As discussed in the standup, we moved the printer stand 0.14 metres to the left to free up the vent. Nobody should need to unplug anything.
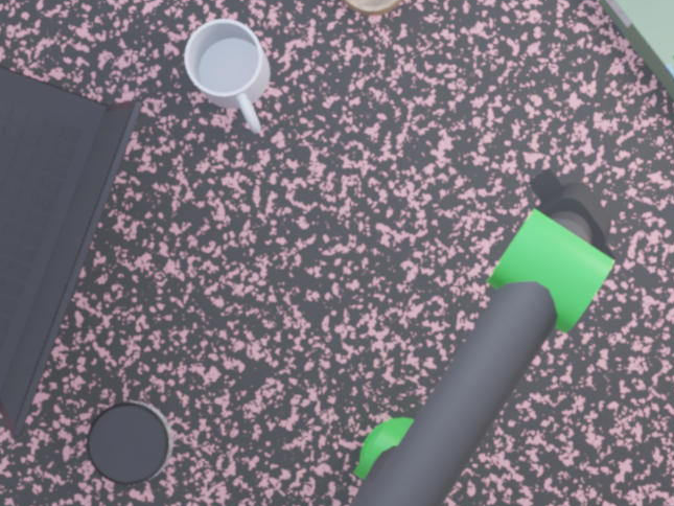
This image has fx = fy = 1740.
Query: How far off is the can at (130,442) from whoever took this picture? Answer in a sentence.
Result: The camera sees the can at (130,442) at a depth of 1.78 metres.
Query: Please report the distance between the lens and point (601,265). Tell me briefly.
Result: The z-distance from the camera to point (601,265) is 1.26 metres.
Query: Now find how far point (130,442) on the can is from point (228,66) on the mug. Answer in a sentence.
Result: The Euclidean distance from point (228,66) on the mug to point (130,442) on the can measures 0.4 metres.
